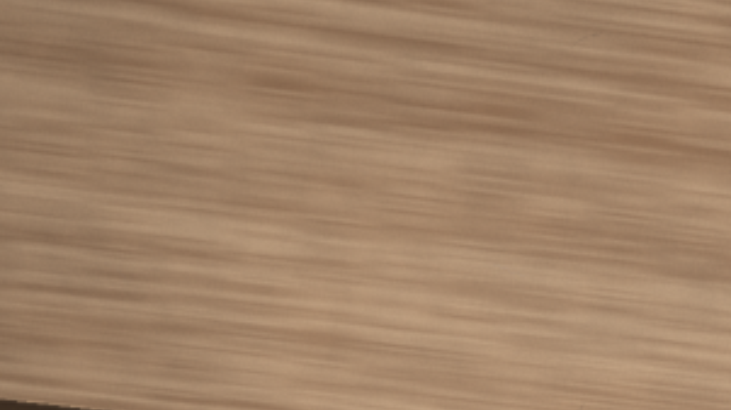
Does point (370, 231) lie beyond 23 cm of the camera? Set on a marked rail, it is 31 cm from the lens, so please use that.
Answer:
Yes
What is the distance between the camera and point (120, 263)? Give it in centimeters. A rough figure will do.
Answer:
32 cm
